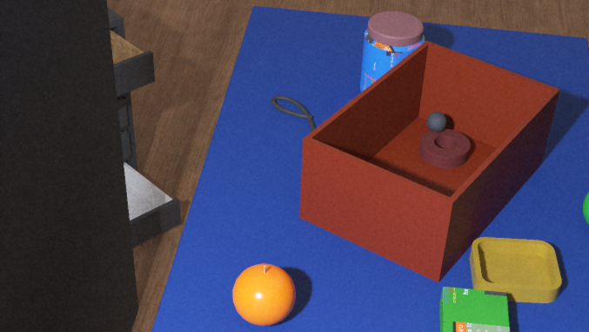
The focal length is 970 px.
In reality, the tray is 104 mm wide.
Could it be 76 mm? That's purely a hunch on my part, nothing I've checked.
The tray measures 104 mm across.
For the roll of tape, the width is 65 mm.
